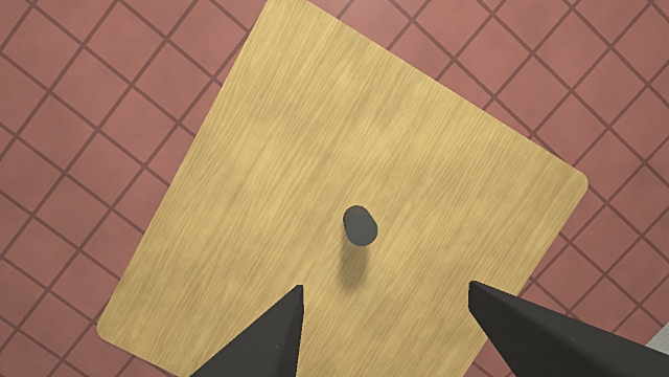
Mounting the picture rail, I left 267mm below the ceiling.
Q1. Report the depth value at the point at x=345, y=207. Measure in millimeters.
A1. 312

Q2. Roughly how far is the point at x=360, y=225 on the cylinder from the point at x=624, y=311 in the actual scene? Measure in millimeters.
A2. 319

